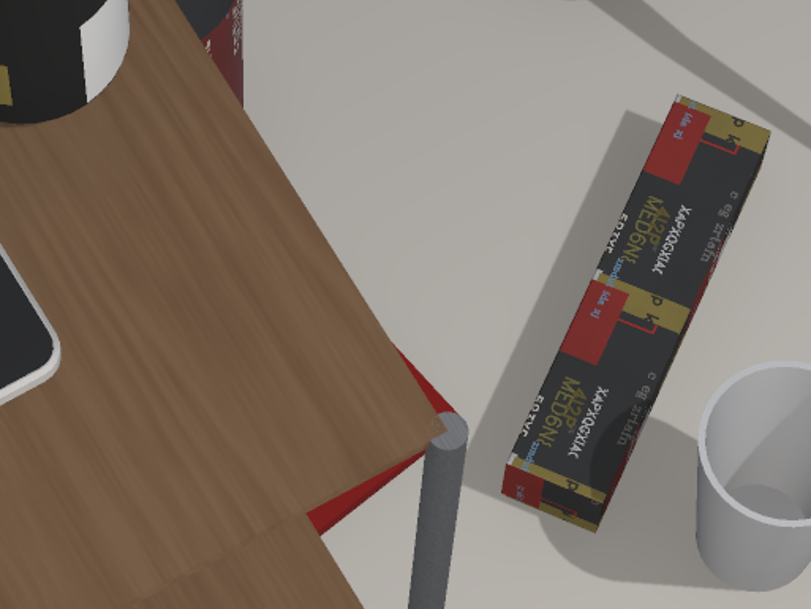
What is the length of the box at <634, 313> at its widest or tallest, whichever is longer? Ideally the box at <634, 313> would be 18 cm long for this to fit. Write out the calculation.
Depth ≈ 164.7 cm
Opposite edges: (544, 512), (725, 112)
Span in pixels = sqrt((725 - 544)^2 + (512 - 112)^2) = 439 px
Focal length ≈ 3670 px
Physical span = depth * span in pixels / focal length = 164.7 * 439 / 3670 = 19.7 cm
